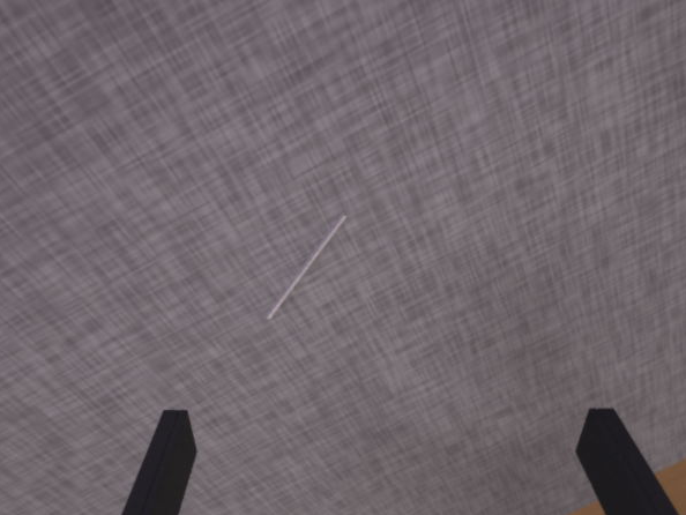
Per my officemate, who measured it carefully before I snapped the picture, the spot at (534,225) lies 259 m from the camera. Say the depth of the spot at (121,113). About 190 millimetres from the camera.
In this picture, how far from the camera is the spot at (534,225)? That 259 m doesn't fit this picture. I'd estimate 259 millimetres.
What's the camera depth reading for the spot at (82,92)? About 184 millimetres from the camera.
